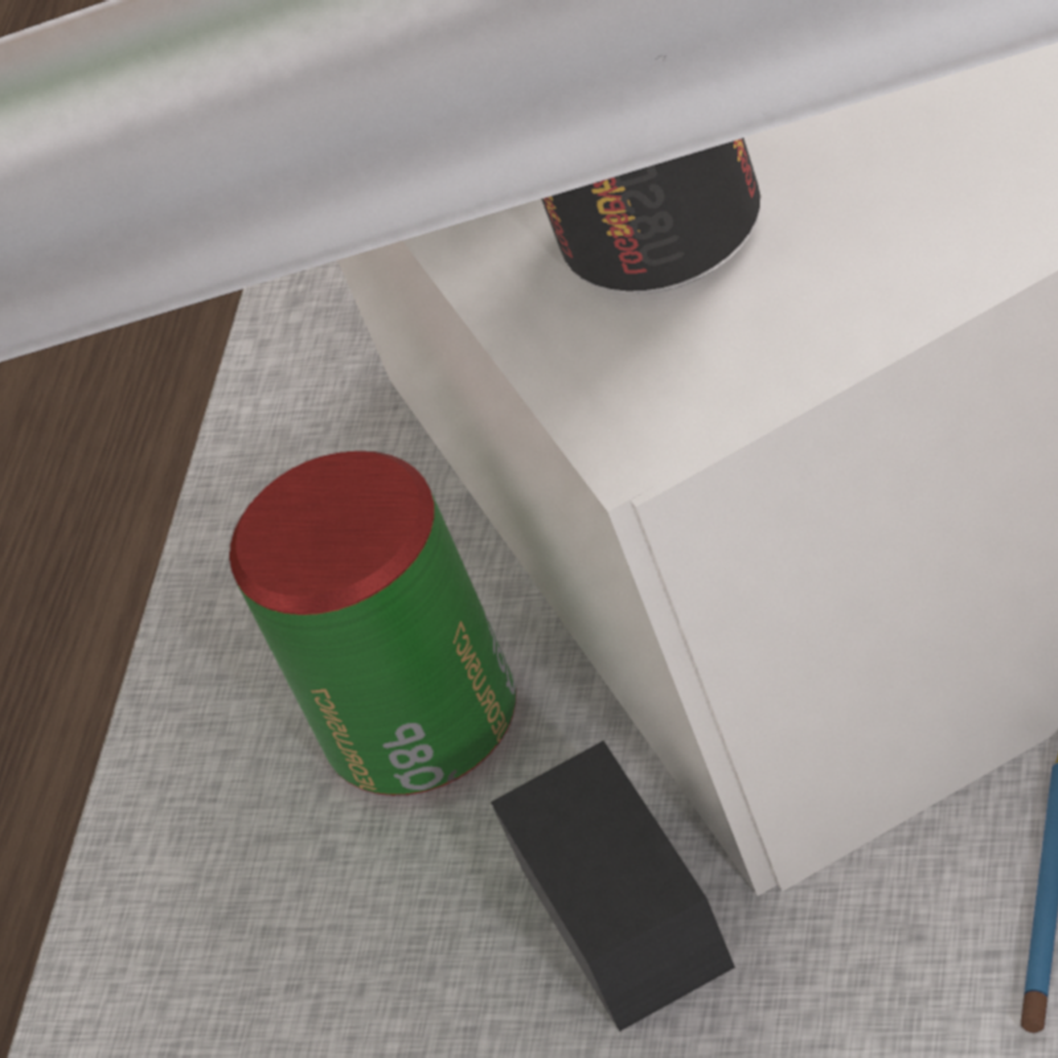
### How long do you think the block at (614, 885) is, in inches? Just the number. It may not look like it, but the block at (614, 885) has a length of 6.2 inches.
6.2

